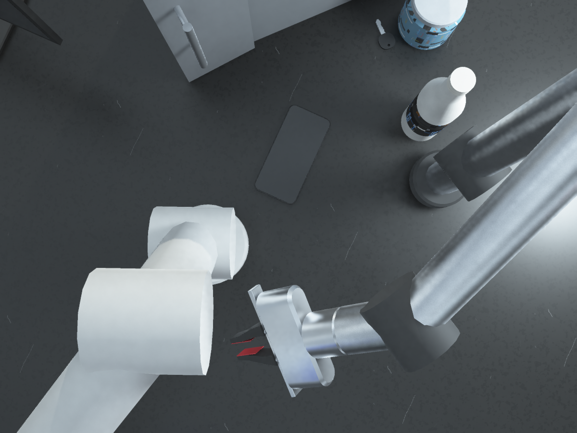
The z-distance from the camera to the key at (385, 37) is 96 cm.
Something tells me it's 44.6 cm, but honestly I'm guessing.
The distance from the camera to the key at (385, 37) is 96 cm.
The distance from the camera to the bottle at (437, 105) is 78.9 cm.
